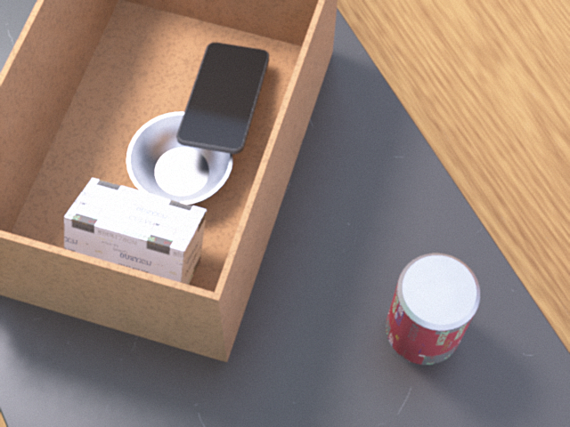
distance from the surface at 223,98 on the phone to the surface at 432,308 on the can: 33 cm.
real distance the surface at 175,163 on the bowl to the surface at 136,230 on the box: 14 cm.
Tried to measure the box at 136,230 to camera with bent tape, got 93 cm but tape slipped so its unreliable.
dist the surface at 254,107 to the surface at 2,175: 27 cm.
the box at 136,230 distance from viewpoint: 95 cm.
